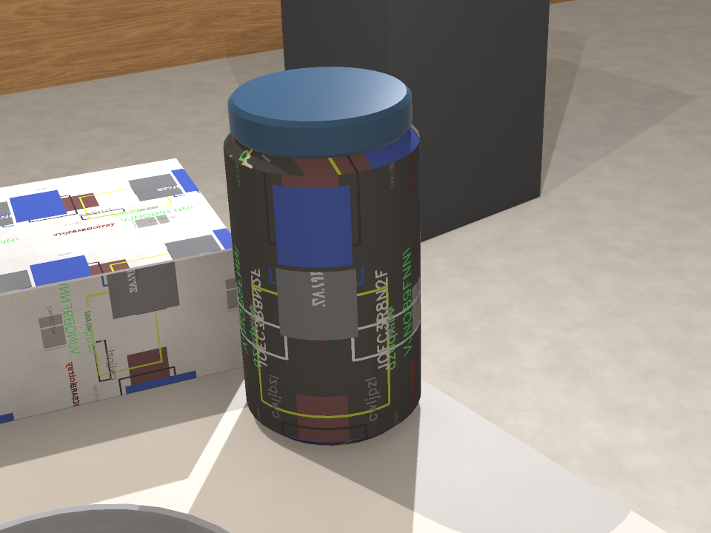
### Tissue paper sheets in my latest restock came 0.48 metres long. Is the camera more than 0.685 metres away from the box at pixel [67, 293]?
no

